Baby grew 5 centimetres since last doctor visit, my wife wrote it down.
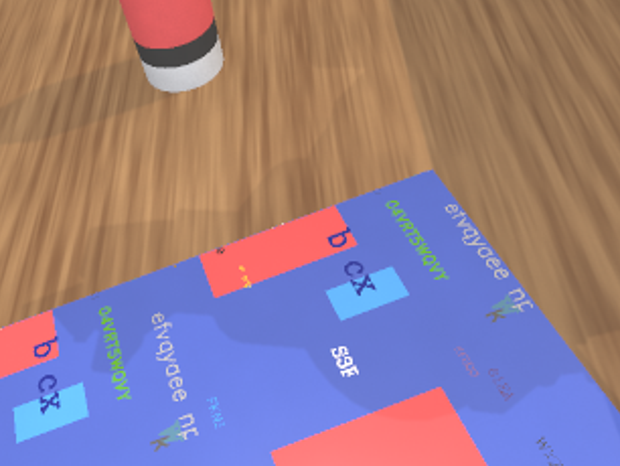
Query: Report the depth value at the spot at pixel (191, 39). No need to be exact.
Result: About 29 centimetres.
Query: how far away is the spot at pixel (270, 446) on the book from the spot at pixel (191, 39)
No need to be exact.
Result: About 20 centimetres.
